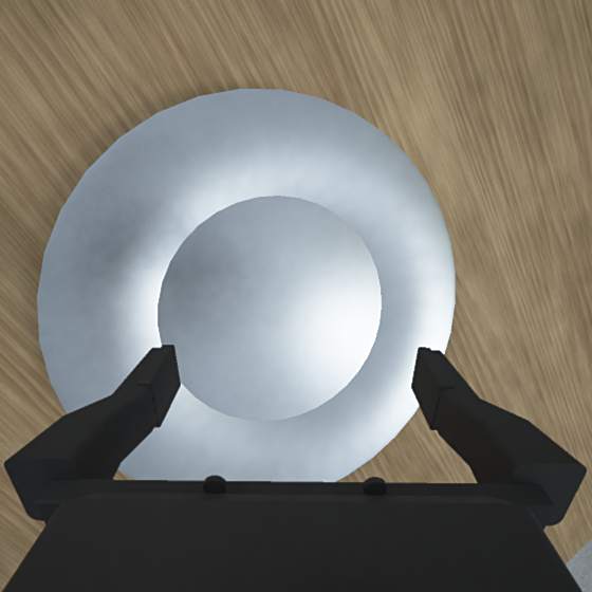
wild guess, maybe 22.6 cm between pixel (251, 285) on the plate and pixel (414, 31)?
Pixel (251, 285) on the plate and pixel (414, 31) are 19.3 cm apart.
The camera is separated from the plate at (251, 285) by 20.8 cm.
